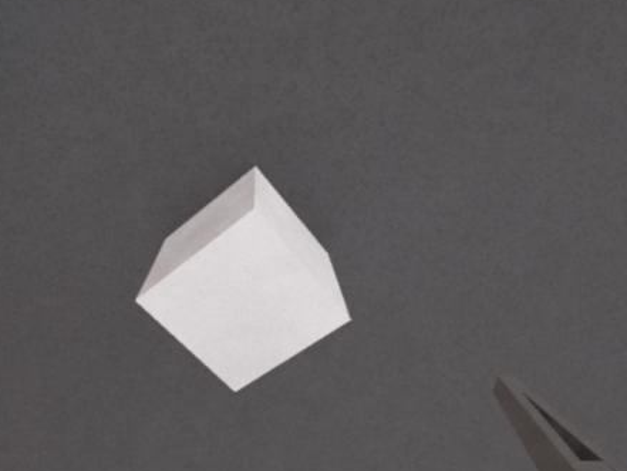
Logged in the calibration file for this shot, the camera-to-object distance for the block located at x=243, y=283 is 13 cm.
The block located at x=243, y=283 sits 13 cm from the camera.
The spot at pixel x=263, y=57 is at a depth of 15.1 cm.
